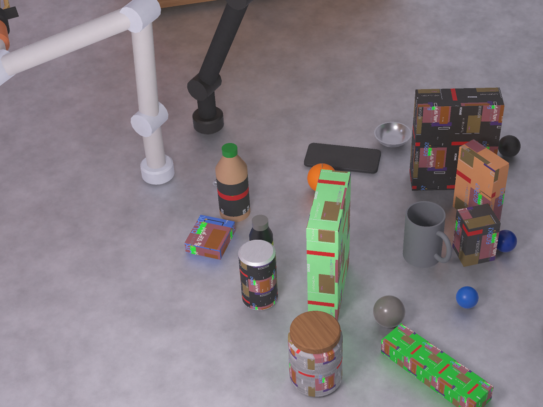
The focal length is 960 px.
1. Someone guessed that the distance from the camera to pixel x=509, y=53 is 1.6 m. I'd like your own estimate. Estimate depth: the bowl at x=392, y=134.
roughly 2.11 m
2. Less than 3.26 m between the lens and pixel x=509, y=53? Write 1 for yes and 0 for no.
1
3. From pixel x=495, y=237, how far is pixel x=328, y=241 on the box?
roughly 0.37 m
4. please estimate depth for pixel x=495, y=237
roughly 1.78 m
